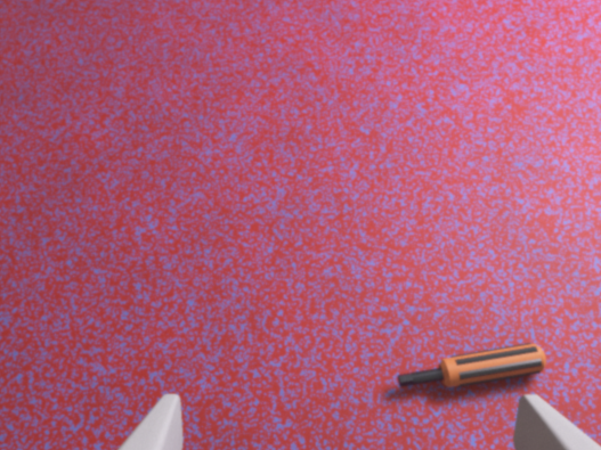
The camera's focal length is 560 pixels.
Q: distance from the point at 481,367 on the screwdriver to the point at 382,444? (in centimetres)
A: Roughly 8.9 cm
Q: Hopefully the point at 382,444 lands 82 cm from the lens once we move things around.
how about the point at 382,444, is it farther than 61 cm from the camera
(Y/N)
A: N
